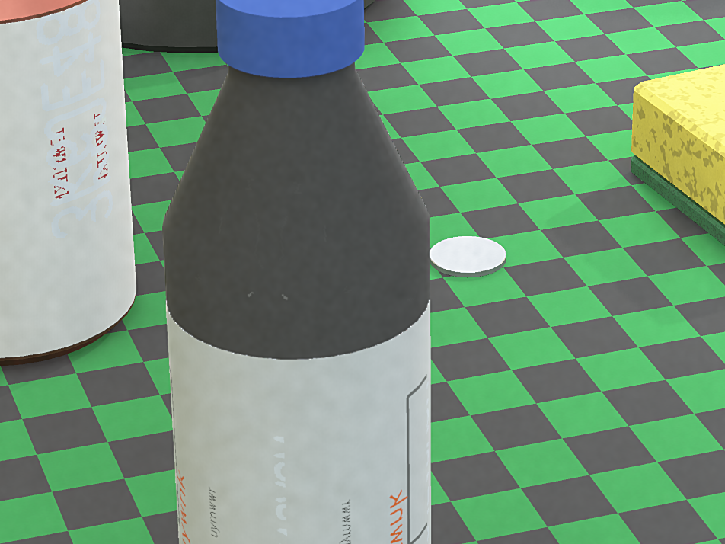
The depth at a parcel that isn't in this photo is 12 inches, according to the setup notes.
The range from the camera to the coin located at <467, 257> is 32 inches.
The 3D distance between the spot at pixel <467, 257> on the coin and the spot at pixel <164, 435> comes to 5 inches.
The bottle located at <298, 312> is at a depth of 22 inches.
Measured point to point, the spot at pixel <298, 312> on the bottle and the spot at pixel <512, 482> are 7 inches apart.
